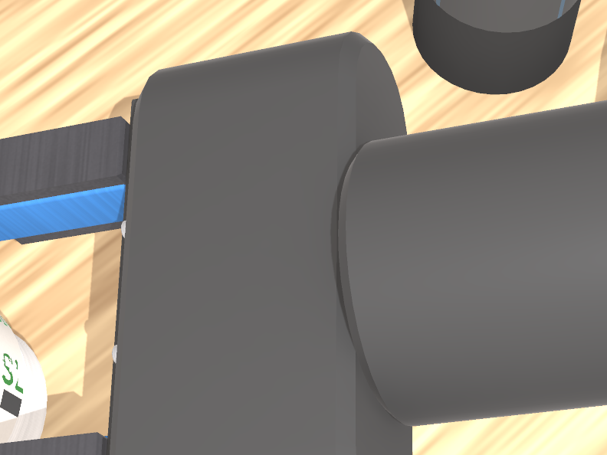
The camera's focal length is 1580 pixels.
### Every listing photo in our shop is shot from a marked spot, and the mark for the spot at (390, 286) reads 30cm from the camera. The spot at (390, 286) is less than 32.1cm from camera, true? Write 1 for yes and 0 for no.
1

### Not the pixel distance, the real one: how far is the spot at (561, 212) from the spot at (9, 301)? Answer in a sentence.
Taking depth into account, the spot at (561, 212) and the spot at (9, 301) are 21.8cm apart.

